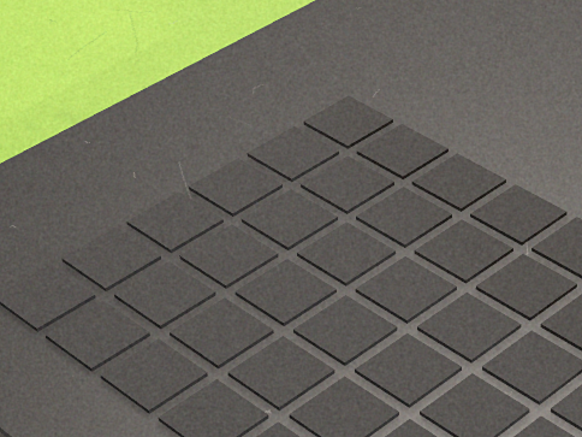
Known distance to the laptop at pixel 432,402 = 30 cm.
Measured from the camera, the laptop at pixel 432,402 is 30 cm away.
